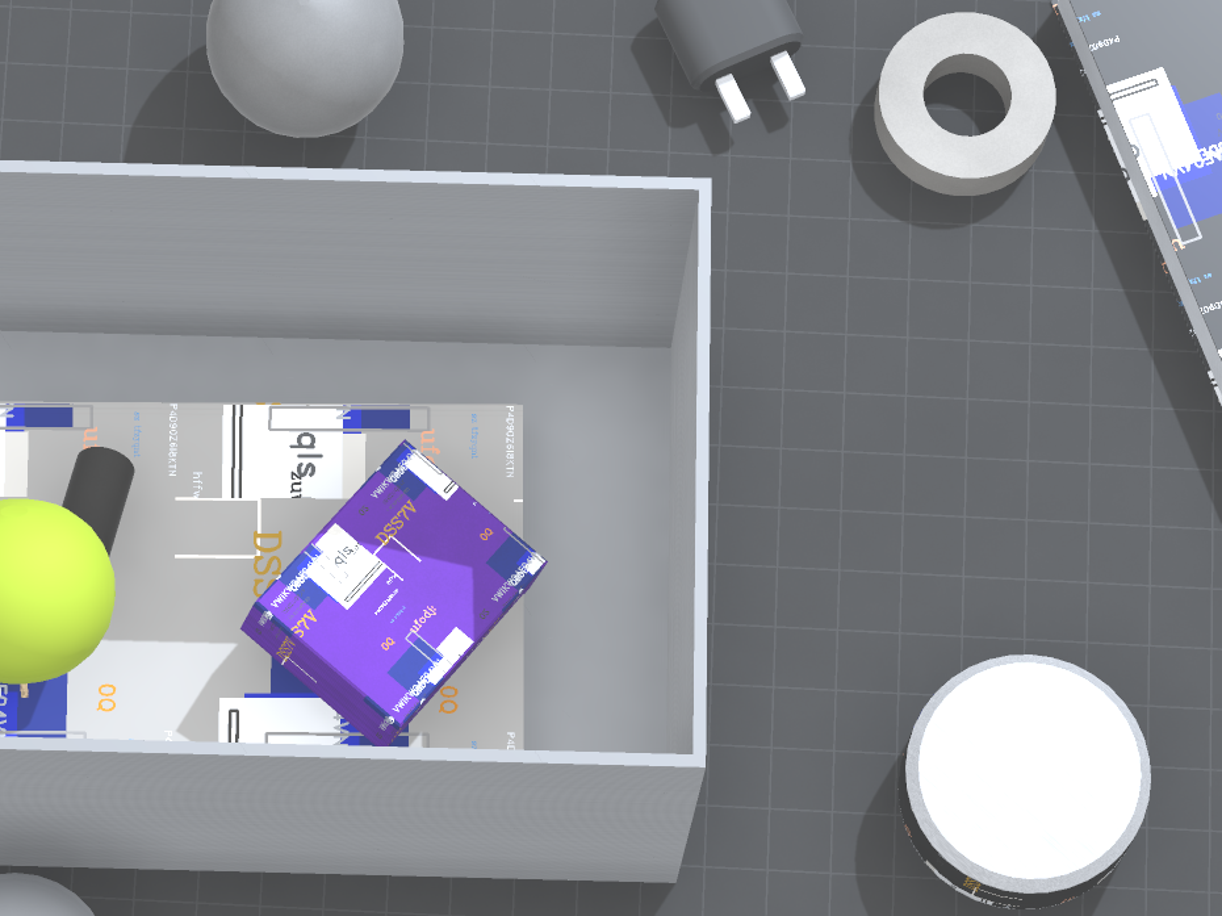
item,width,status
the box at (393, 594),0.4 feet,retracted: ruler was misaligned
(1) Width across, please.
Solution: 0.3 feet
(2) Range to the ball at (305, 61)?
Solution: 6.3 feet
